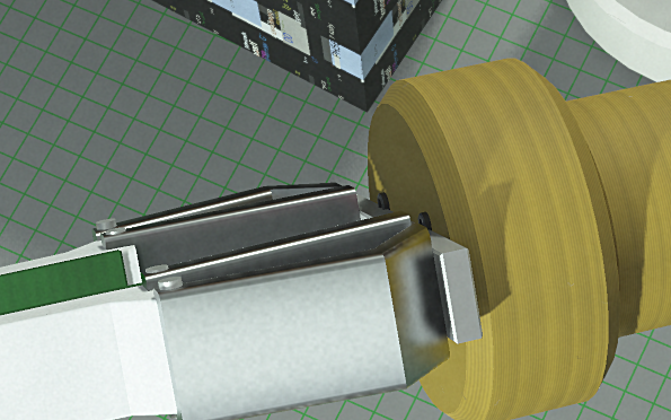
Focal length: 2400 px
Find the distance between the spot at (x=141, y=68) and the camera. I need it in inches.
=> 34.1
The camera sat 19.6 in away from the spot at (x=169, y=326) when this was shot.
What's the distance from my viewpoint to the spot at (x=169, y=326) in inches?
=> 19.6
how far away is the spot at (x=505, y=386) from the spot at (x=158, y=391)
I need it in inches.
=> 3.2
